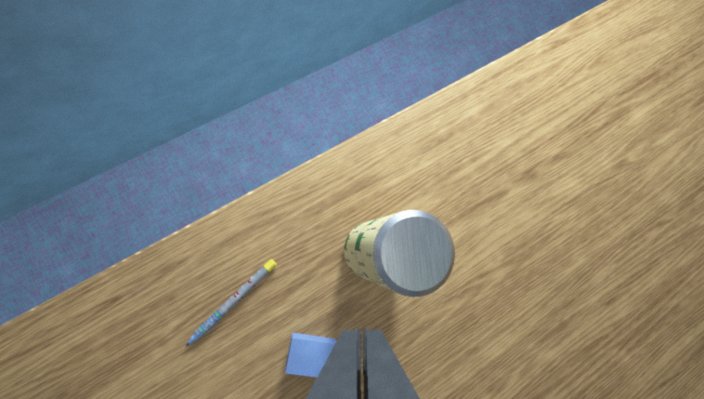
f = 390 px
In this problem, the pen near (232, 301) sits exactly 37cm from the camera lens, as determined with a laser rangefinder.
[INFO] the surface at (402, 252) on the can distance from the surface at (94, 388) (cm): 31
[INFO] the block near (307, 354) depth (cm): 36
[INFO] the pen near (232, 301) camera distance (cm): 37
